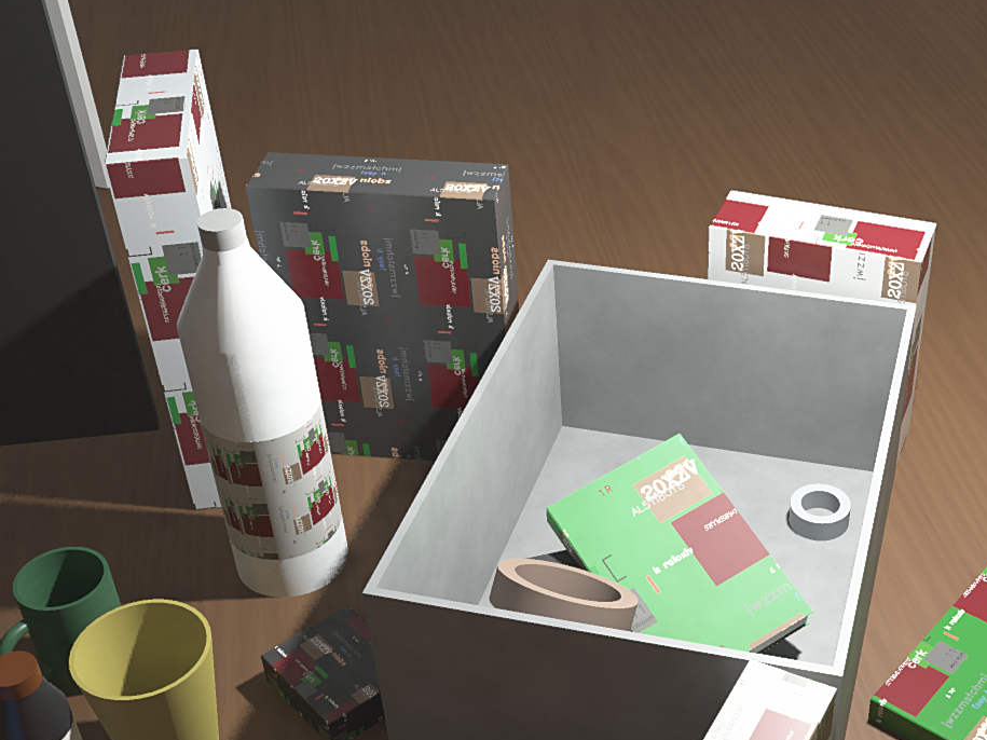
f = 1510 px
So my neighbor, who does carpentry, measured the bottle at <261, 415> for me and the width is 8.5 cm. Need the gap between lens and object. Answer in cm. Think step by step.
Actual size ~ 8.5 cm (as stated)
Edge pixels: (199, 417), (317, 387)
Apparent size = sqrt((317 - 199)**2 + (417 - 387)**2) = 122 px
Distance from the camera = focal length * actual size / apparent size = 1510 * 8.5 / 122 = 105.2 cm
